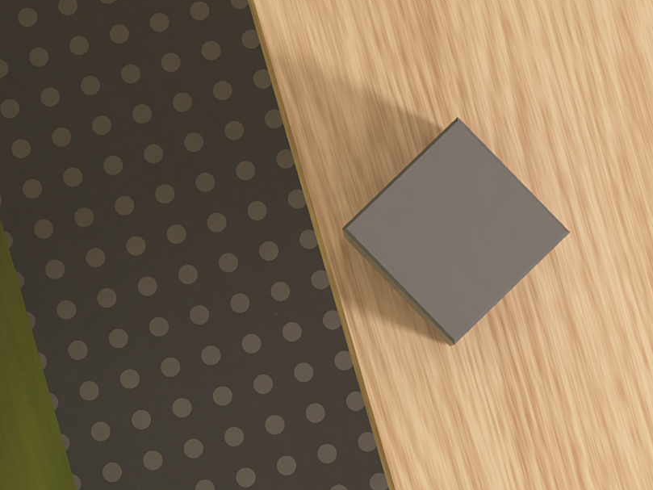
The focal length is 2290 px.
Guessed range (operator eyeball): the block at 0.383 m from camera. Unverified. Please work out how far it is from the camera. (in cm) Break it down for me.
Real size ≈ 5.2 cm
Edge pixels: (394, 289), (513, 174)
Size in the image = √((513 - 394)² + (289 - 174)²) = 165 px
Depth = focal length × real size / size in the image = 2290 × 5.2 / 165 = 72.2 cm
